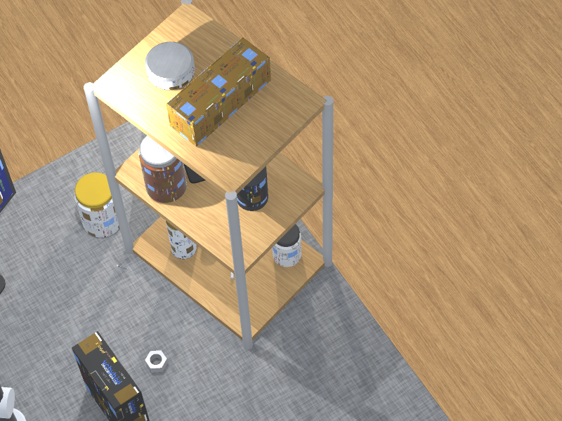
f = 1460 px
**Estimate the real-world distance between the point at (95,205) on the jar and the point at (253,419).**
Roughly 0.54 metres

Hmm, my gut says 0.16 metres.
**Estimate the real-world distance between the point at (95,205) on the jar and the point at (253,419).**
Roughly 0.54 metres

